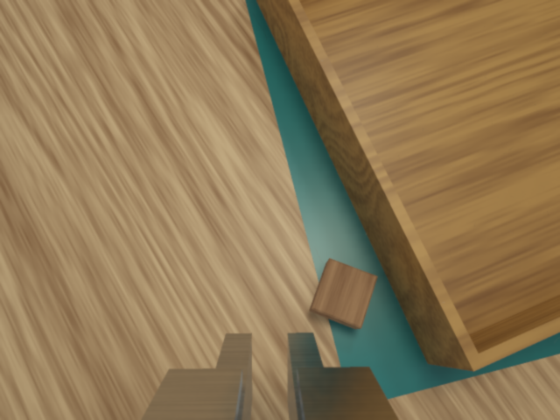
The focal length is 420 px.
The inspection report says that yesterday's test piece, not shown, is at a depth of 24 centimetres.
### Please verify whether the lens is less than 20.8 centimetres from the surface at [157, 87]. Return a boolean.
false

